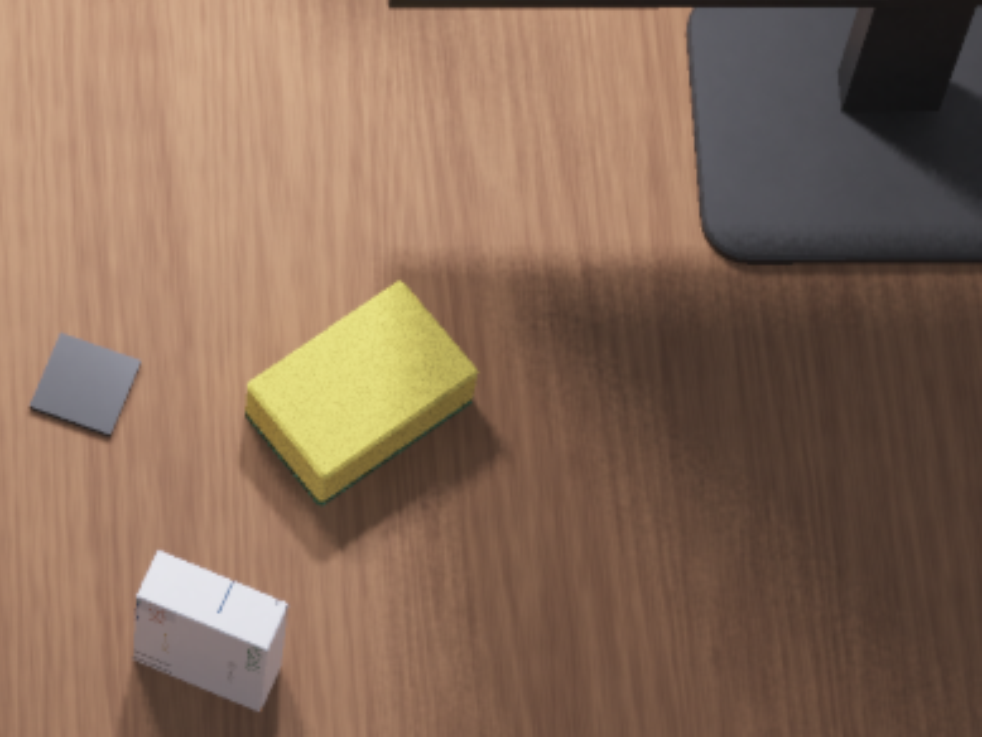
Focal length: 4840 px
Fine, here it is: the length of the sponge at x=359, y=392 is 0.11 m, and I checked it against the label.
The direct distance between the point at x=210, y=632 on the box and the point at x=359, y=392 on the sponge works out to 0.18 m.
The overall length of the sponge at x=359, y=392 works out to 0.11 m.
